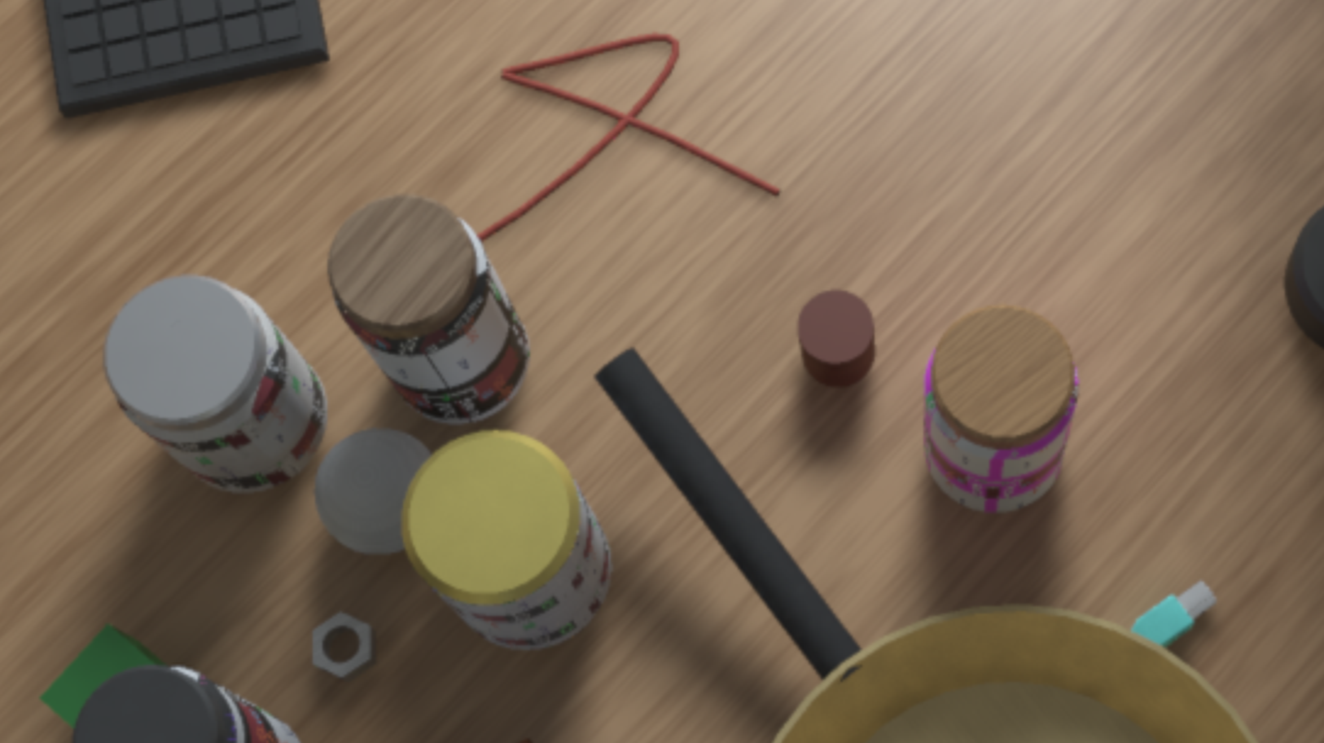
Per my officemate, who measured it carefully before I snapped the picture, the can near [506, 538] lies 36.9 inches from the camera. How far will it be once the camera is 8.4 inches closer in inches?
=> 28.5 inches
